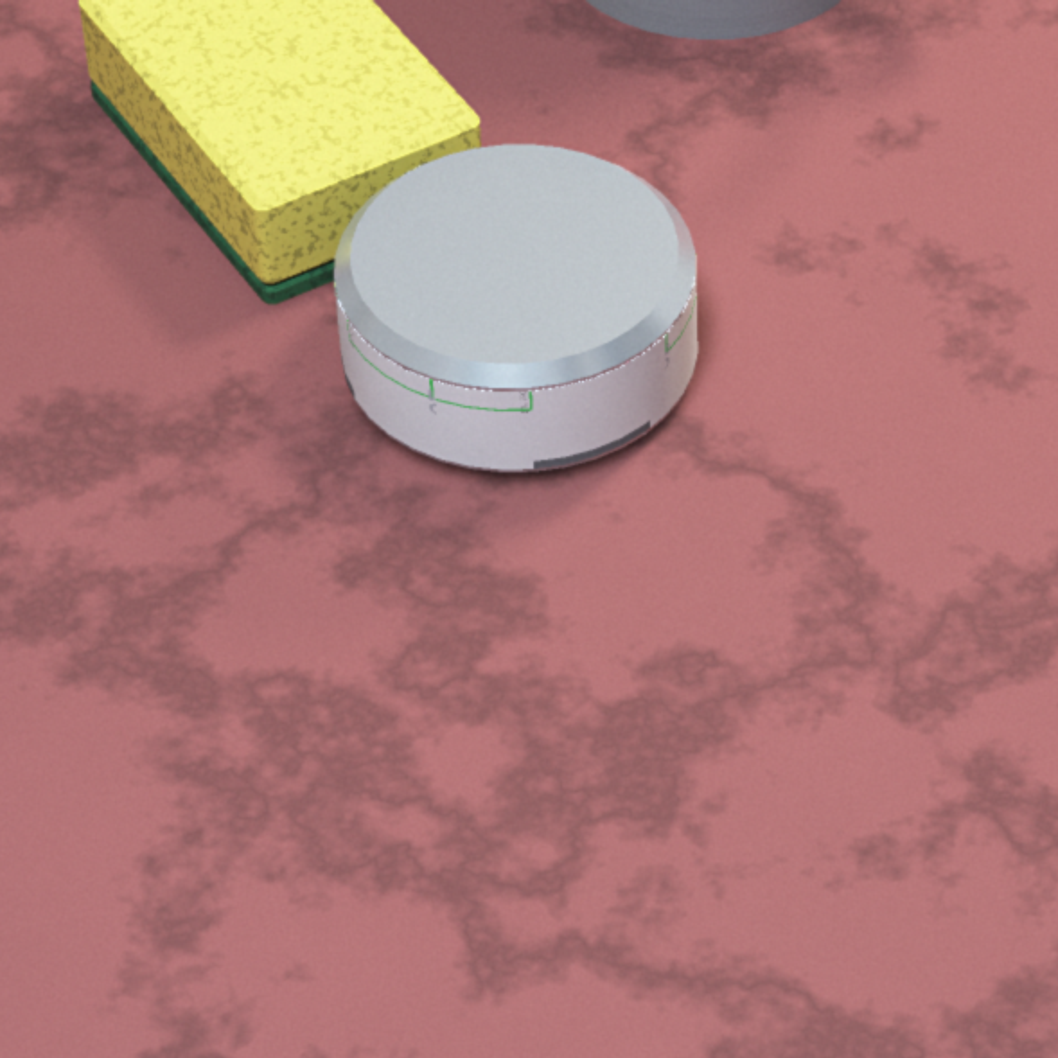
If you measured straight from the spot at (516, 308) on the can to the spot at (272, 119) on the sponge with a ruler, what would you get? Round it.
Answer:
About 9 centimeters.
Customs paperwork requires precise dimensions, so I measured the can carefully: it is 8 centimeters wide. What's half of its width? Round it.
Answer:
4 centimeters.
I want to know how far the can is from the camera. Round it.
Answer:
About 106 centimeters.
